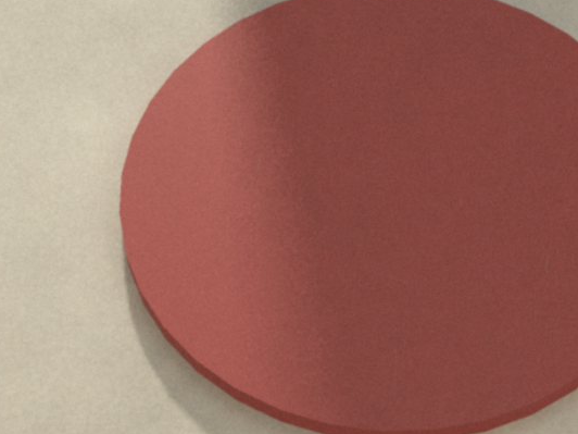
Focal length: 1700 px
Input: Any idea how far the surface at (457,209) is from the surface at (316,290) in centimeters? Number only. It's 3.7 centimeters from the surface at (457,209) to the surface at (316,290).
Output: 3.7
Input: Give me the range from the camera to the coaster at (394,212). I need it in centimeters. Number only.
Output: 36.9
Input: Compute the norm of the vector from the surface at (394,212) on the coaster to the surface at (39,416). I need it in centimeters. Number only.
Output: 8.7
